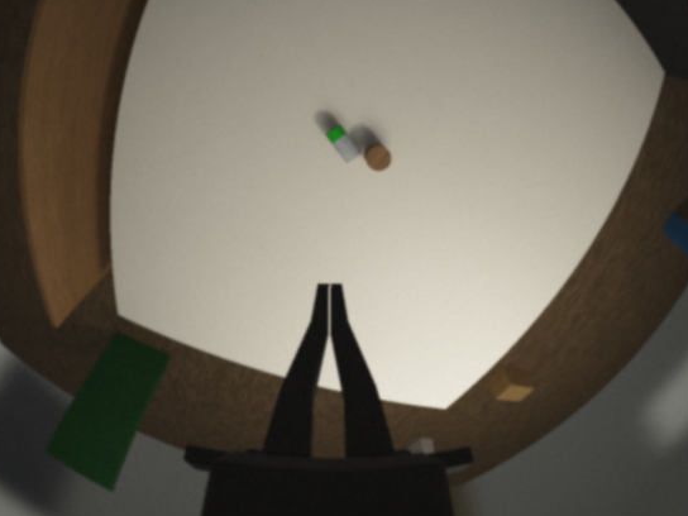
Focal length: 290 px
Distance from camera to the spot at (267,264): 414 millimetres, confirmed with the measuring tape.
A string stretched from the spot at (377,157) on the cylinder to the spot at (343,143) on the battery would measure 42 millimetres.
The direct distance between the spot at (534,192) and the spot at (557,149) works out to 76 millimetres.
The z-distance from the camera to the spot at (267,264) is 414 millimetres.
